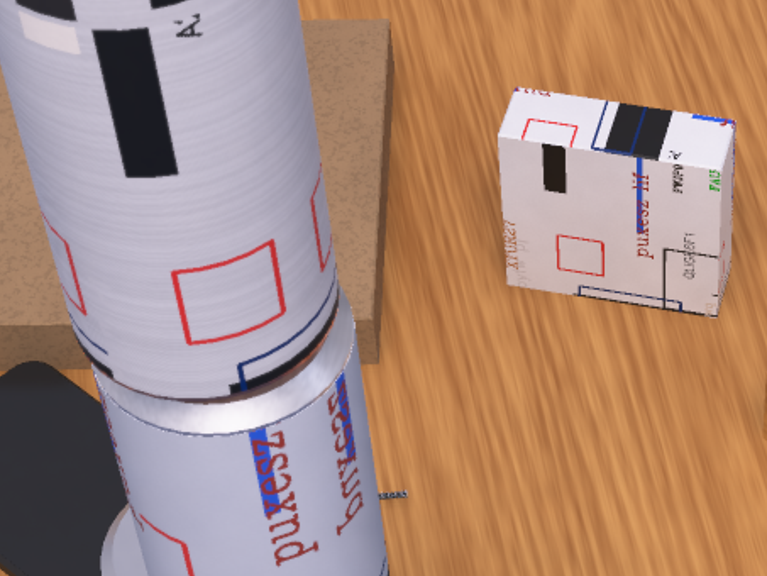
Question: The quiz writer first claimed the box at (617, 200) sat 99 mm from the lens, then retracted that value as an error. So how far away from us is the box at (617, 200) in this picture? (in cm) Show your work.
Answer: Actual size ≈ 8.6 cm
Opposite edges: (501, 185), (732, 220)
Apparent size = √((732 − 501)² + (220 − 185)²) = 234 px
Focal length ≈ 2490 px
Depth = focal length × actual size ÷ apparent size = 2490 × 8.6 ÷ 234 = 91.5 cm
